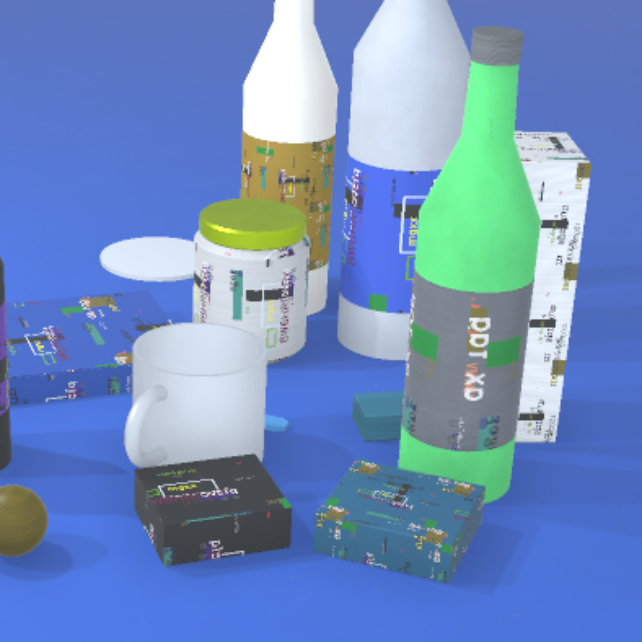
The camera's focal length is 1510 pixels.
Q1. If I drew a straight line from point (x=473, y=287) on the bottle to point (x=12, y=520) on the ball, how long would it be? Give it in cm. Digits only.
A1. 31

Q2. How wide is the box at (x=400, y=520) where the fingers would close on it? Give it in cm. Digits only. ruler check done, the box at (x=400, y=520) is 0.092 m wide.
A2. 9.2

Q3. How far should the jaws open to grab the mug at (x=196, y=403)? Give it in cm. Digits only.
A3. 8.9

